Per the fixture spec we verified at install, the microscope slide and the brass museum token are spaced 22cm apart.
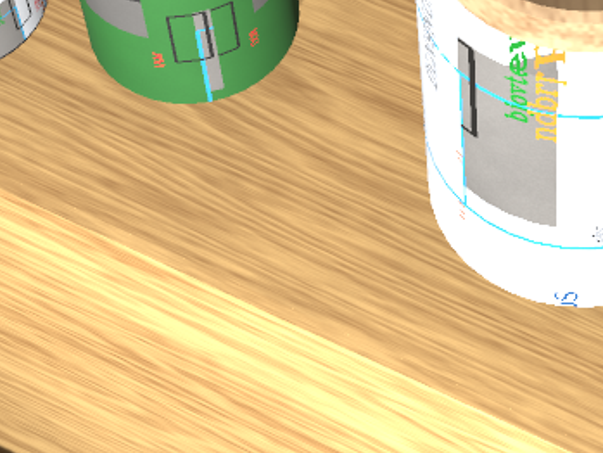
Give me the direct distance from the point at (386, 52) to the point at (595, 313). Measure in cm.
10.3 cm
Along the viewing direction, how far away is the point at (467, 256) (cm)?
66.2 cm
